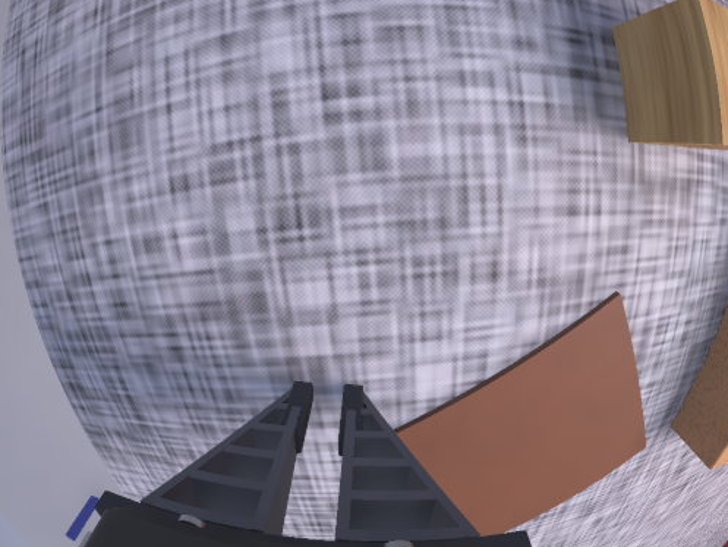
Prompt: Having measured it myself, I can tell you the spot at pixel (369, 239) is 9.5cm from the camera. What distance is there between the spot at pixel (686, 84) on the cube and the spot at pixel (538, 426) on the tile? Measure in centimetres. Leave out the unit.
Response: 12.2

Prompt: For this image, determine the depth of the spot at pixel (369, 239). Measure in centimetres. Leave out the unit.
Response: 9.5

